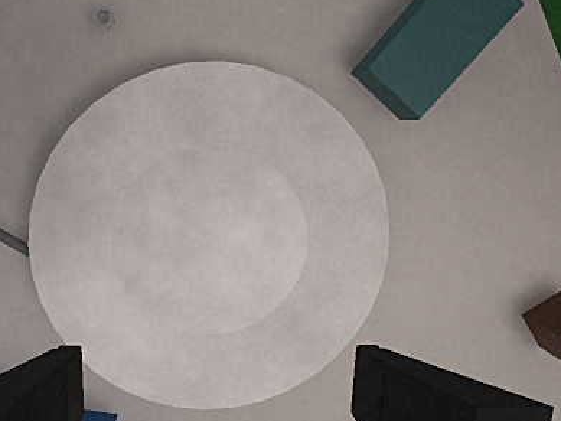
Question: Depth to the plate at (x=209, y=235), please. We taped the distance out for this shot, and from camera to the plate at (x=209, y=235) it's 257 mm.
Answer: 257 mm

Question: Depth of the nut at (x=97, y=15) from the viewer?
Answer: 217 mm

